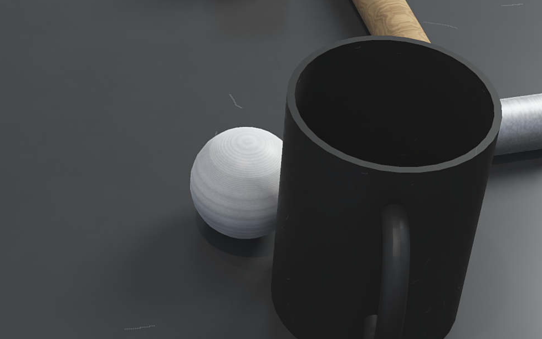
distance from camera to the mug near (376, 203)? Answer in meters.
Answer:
0.47 m
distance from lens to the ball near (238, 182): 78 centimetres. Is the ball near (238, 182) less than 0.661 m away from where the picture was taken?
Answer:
No
